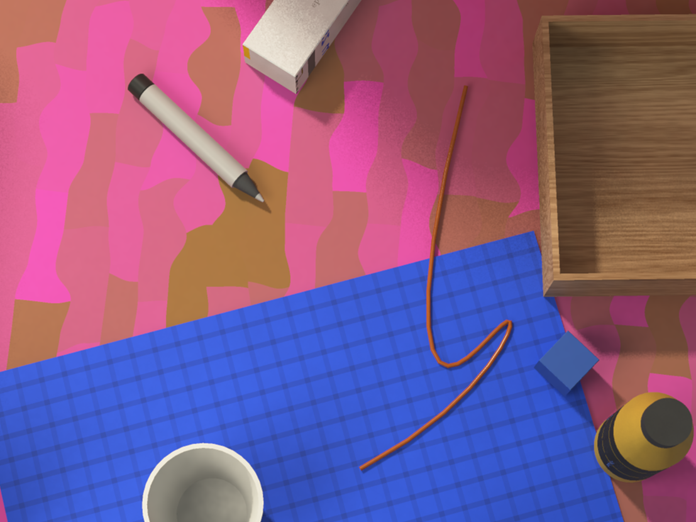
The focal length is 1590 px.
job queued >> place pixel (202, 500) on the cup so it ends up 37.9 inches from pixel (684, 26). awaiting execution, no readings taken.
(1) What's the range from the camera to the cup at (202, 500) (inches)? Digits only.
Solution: 43.3
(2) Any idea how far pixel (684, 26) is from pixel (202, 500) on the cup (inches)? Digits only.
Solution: 18.9
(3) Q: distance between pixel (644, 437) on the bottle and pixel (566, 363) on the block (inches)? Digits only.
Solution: 4.4
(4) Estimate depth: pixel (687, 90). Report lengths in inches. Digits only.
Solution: 46.3
